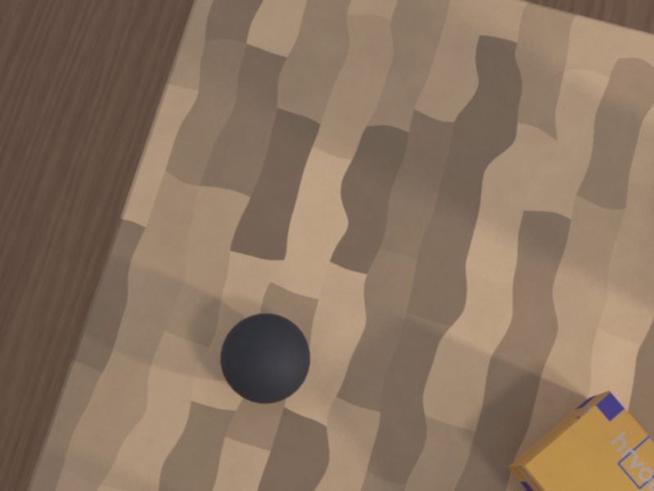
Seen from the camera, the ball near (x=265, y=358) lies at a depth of 440 mm.
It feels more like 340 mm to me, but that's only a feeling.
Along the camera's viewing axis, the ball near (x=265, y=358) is 440 mm out.
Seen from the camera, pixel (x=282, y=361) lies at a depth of 442 mm.
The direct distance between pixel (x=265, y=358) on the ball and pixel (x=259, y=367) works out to 5 mm.
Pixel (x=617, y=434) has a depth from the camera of 434 mm.
